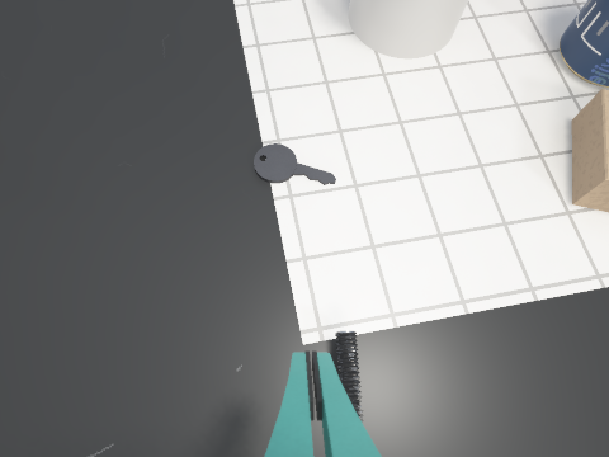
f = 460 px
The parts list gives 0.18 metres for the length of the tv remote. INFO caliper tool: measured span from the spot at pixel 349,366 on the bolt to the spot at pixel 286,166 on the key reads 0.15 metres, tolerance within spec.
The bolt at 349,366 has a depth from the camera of 0.27 metres.
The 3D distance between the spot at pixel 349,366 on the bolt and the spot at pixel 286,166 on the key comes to 0.15 metres.
